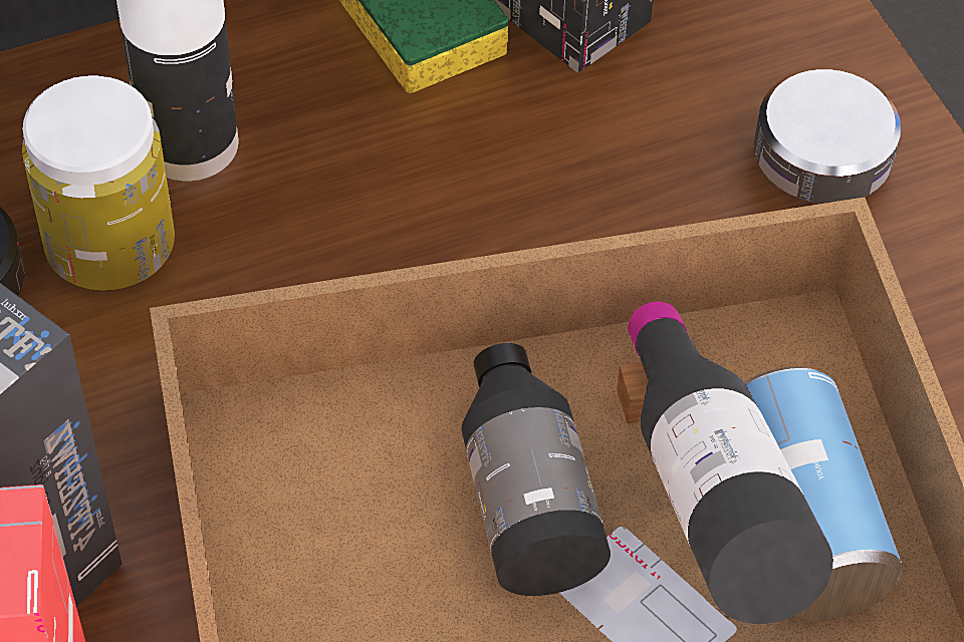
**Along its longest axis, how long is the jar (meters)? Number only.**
0.124

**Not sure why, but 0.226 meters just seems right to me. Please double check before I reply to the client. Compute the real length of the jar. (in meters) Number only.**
0.124

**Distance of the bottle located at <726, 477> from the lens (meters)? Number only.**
1.046

